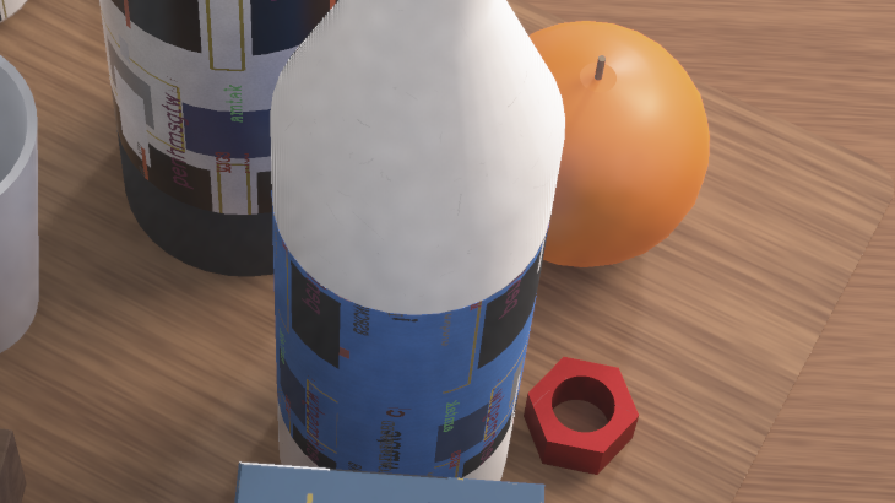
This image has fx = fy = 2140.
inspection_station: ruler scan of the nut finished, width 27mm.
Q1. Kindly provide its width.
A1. 27mm

